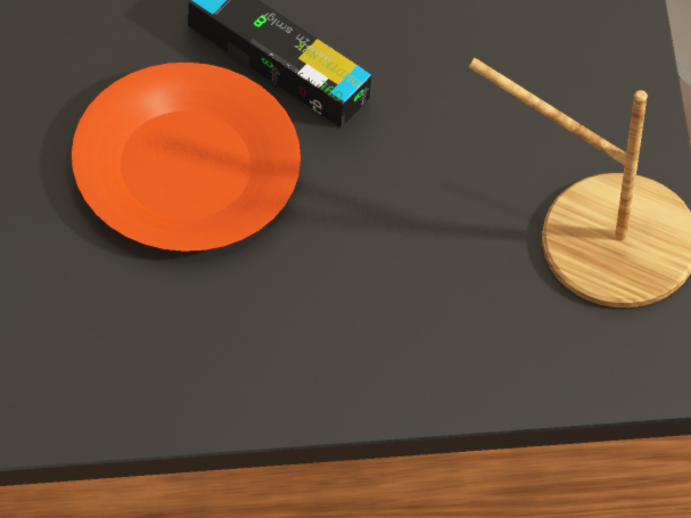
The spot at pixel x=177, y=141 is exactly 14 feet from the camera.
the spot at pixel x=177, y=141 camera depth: 14 feet
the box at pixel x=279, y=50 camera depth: 14 feet
